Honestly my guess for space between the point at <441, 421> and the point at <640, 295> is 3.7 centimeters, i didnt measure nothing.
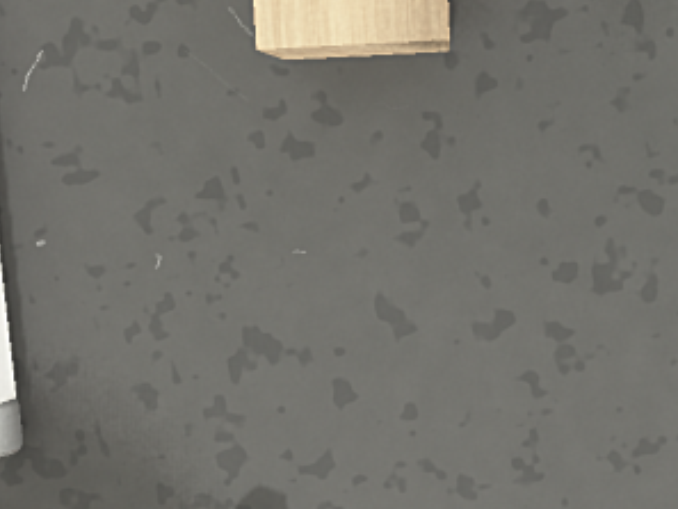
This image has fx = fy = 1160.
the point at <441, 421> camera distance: 22.3 centimeters
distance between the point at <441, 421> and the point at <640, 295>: 4.5 centimeters
